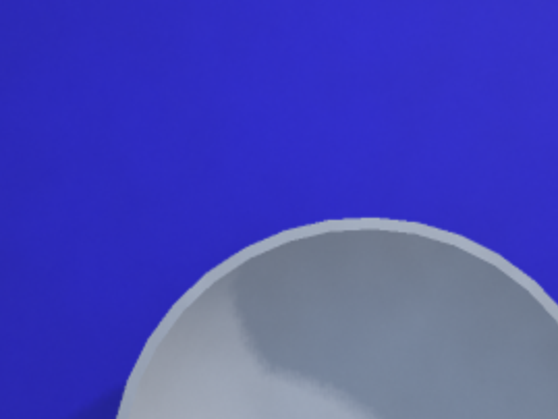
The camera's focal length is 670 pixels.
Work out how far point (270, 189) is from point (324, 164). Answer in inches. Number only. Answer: 0.7
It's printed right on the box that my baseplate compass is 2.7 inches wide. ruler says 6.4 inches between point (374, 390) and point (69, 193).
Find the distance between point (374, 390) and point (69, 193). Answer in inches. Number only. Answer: 6.4
